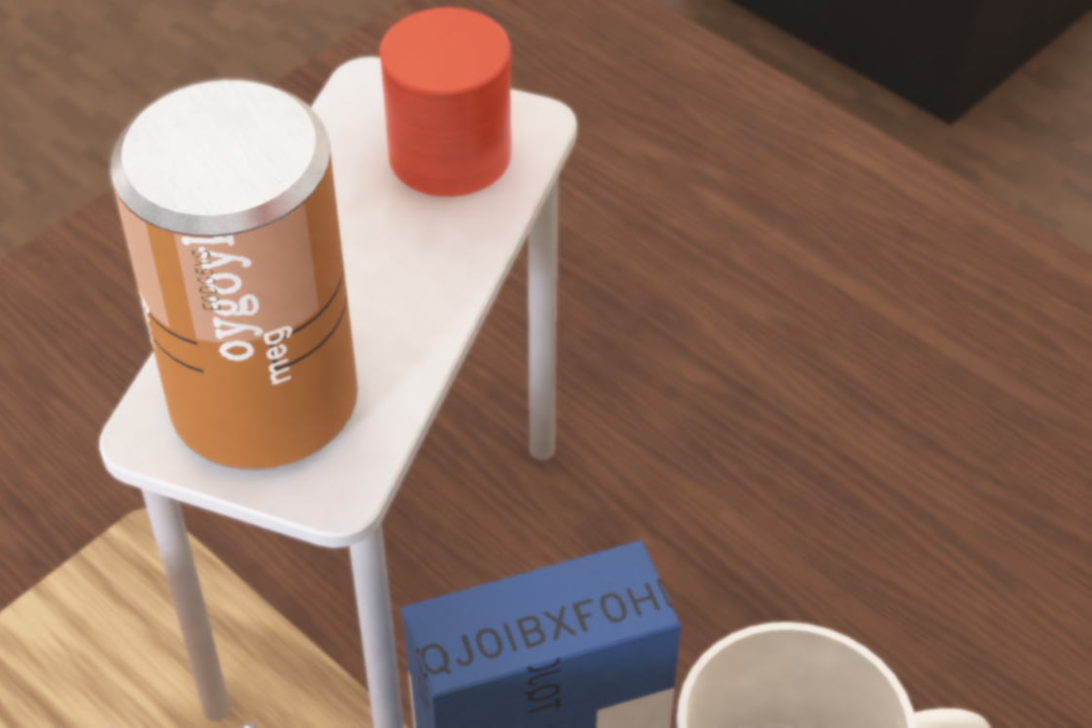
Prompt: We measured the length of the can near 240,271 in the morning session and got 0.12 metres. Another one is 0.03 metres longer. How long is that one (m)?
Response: 0.15

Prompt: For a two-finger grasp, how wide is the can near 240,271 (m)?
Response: 0.057

